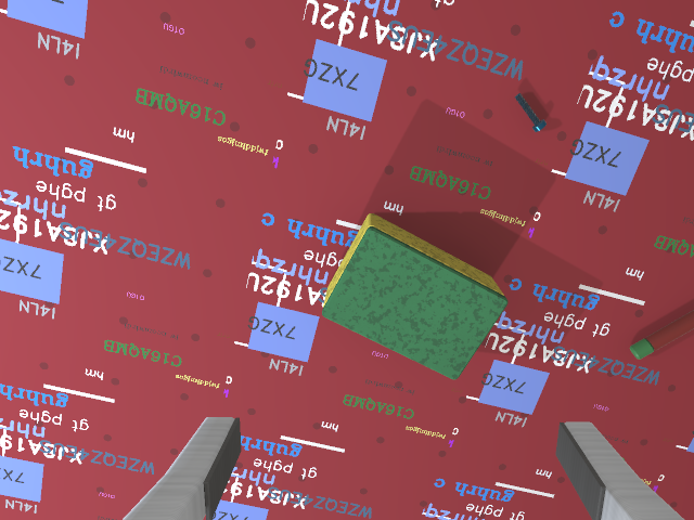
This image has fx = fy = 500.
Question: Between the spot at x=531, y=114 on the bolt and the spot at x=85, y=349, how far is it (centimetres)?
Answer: Approx. 31.4cm

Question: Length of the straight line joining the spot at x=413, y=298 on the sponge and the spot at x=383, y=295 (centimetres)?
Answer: Approx. 1.7cm

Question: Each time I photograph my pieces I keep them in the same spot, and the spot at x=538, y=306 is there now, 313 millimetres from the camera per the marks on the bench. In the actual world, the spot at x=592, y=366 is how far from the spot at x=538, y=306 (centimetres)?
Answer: Approx. 6.1cm

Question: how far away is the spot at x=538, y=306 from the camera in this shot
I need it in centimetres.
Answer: 31.3cm

